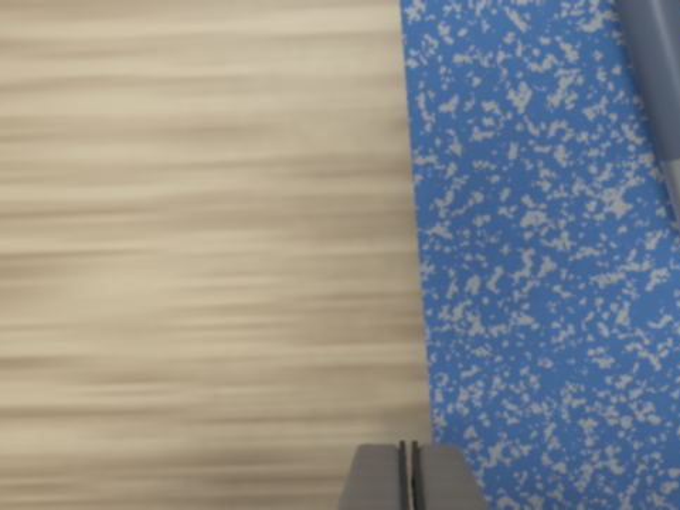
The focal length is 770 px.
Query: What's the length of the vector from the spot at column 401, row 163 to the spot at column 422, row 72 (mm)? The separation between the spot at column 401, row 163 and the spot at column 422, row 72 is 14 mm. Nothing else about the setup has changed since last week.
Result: 14 mm
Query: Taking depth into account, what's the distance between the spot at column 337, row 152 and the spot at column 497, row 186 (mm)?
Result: 25 mm
